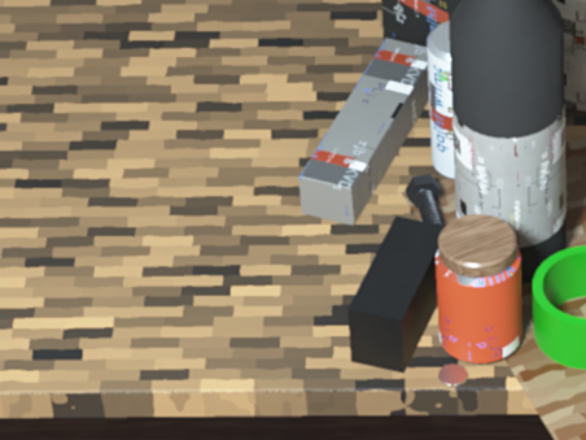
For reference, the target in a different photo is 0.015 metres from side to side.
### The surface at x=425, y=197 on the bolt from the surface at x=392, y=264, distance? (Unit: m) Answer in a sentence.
The vector from the surface at x=425, y=197 on the bolt to the surface at x=392, y=264 has a length of 0.13 metres.

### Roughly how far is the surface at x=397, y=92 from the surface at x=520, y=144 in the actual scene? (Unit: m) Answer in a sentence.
Measured point to point, the surface at x=397, y=92 and the surface at x=520, y=144 are 0.24 metres apart.

